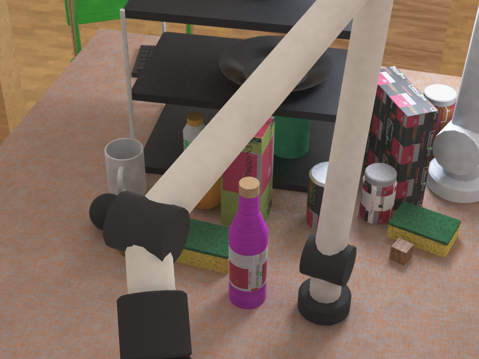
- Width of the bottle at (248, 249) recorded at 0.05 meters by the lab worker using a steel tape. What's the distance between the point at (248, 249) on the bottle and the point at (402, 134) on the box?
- ~0.32 meters
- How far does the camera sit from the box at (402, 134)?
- ~1.24 meters
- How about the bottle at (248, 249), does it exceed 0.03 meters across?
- Yes
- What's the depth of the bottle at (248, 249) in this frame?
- ~1.09 meters
